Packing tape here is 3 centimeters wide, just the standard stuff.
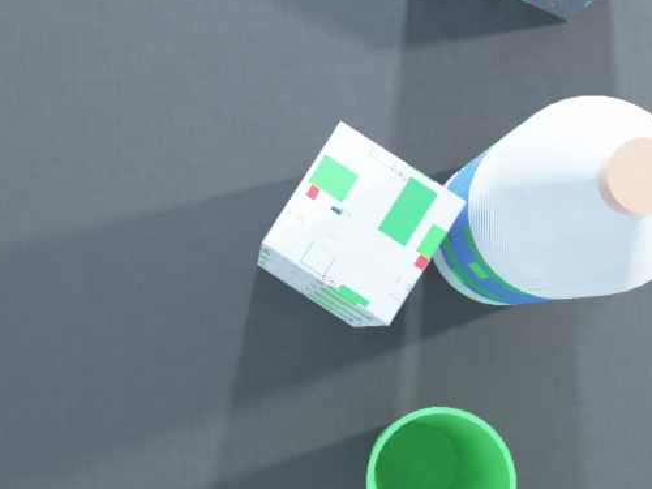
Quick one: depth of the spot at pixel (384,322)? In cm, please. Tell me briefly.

Around 65 centimeters.

